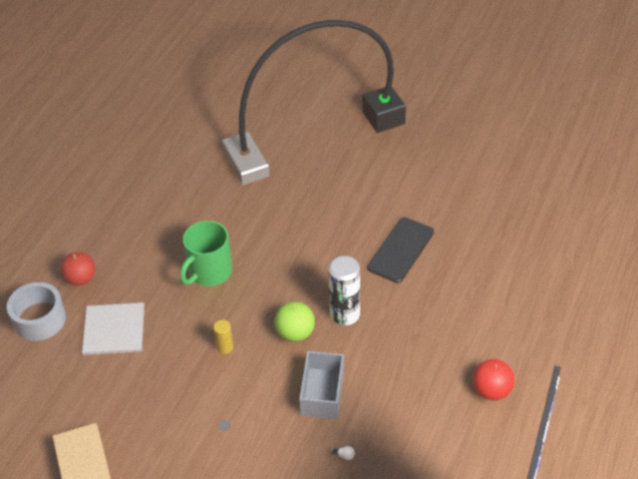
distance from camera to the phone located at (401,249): 2.11 m
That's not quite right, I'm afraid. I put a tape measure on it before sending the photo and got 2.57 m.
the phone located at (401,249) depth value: 2.57 m
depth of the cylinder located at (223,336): 2.36 m
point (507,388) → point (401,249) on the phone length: 0.45 m
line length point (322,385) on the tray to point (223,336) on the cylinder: 0.23 m
